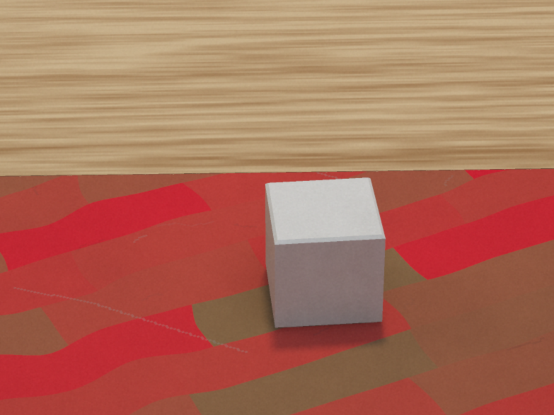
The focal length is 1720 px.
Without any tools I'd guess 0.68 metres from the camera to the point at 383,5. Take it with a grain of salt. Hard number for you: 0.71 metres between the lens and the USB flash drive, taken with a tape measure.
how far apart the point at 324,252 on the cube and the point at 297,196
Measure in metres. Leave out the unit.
0.02
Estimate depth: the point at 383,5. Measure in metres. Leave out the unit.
0.6
